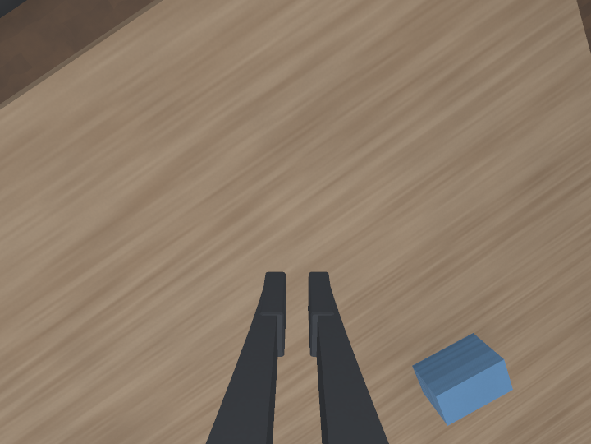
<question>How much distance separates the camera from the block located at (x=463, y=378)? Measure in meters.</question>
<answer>About 0.172 meters.</answer>
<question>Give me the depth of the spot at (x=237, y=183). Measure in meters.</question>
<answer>About 0.146 meters.</answer>
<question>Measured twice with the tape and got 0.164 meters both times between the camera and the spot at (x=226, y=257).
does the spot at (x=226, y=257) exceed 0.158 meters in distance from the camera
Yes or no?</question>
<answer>Yes.</answer>
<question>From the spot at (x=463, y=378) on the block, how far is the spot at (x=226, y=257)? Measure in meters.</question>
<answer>About 0.134 meters.</answer>
